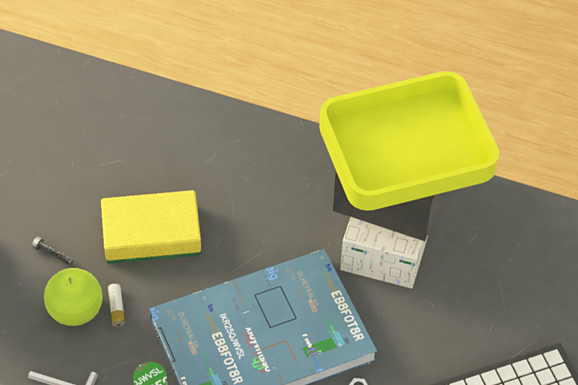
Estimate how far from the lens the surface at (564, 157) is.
approx. 9.5 feet
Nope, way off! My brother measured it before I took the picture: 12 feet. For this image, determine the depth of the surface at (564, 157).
12 feet
